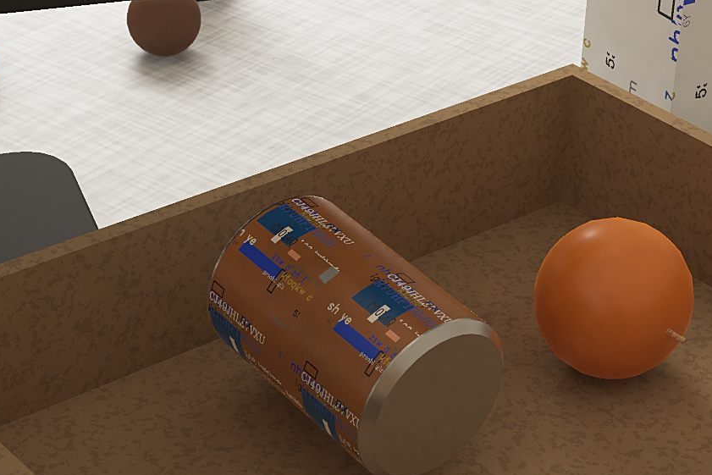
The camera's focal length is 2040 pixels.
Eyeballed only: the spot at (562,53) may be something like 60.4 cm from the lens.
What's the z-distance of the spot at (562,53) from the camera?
120.5 cm
